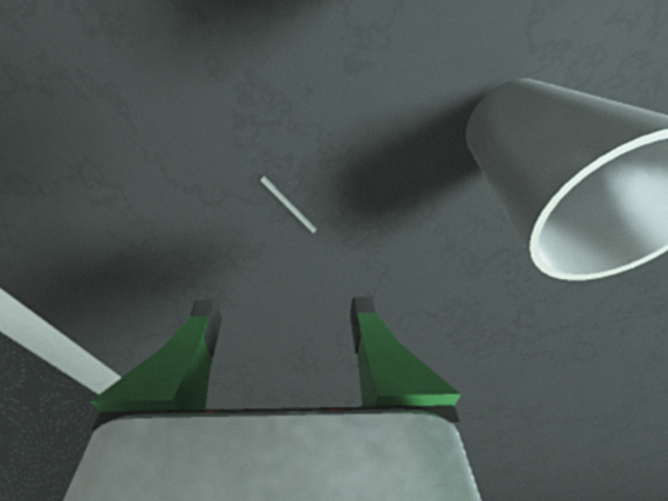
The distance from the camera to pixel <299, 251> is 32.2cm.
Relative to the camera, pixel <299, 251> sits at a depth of 32.2cm.
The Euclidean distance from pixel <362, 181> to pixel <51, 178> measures 24.7cm.
